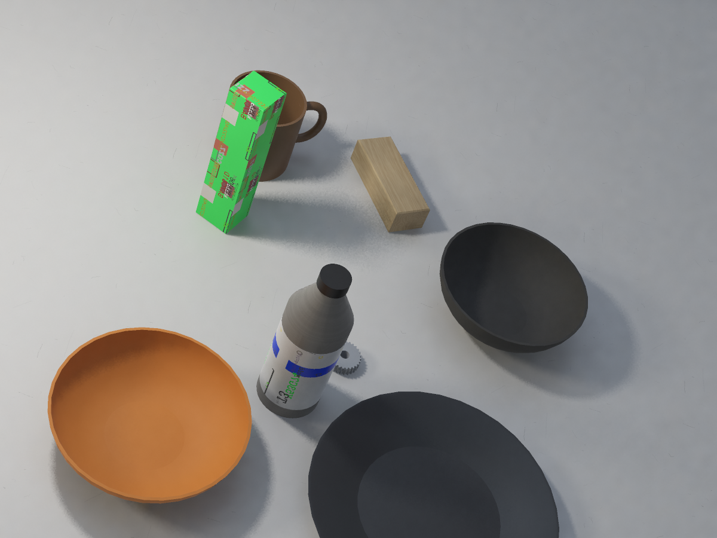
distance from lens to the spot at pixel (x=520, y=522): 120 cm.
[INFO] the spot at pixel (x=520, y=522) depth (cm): 120
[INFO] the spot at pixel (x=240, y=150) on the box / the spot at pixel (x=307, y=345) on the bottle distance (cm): 23
